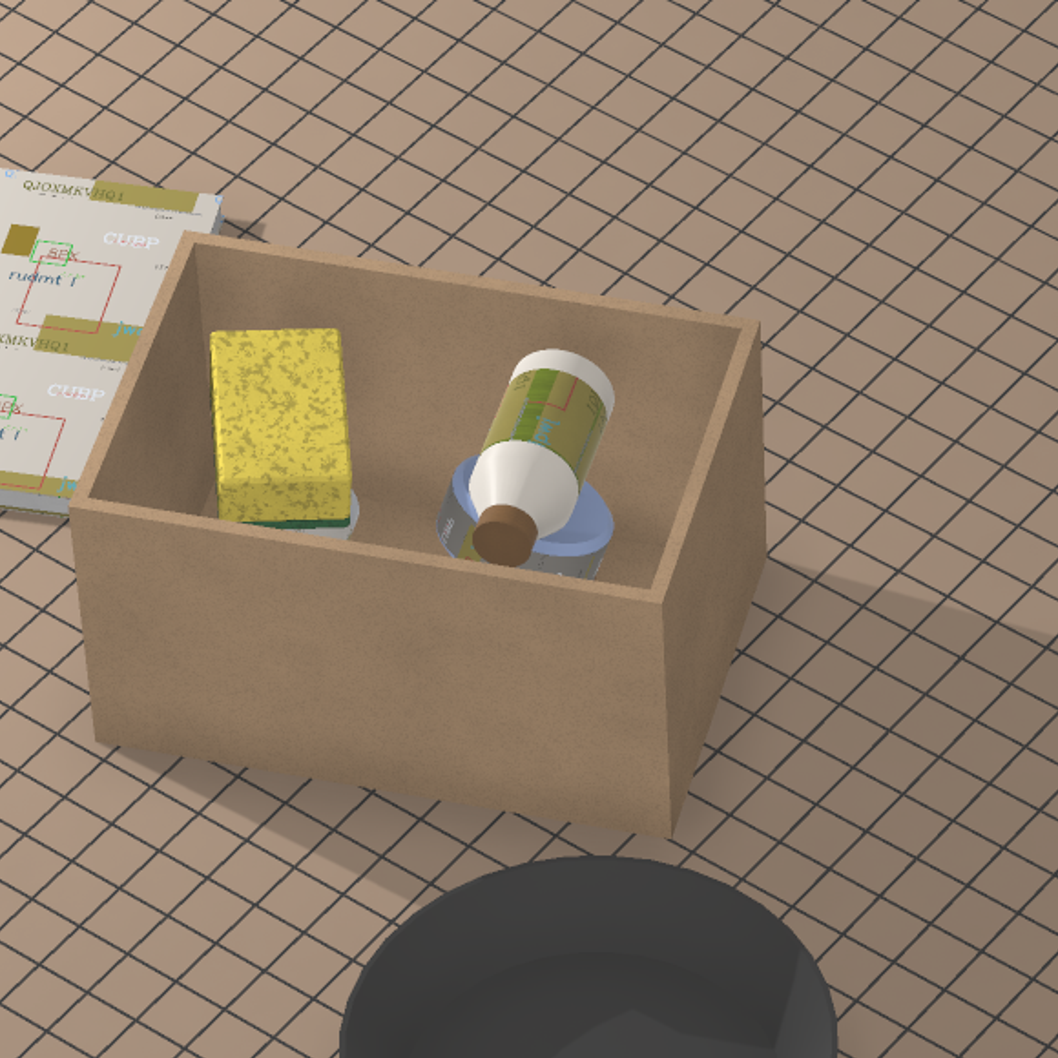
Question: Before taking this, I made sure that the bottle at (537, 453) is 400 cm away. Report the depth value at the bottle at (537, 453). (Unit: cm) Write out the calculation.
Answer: Depth = 400.0 cm (given)
Answer: 400.0 cm
